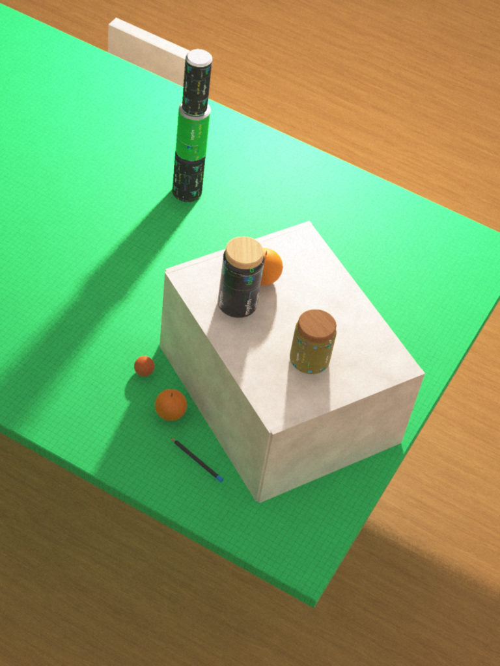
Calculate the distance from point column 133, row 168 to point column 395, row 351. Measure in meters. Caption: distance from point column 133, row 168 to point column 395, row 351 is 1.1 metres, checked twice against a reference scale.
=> 1.1 metres.
